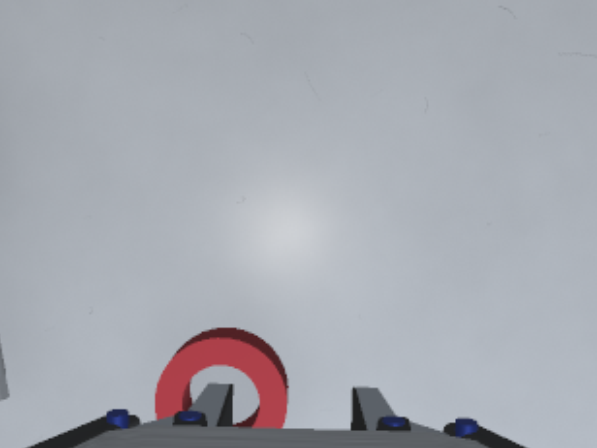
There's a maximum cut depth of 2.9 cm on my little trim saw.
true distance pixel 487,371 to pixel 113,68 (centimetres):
20.9
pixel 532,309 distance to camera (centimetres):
28.3
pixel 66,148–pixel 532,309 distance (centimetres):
21.4
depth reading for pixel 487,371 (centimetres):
28.5
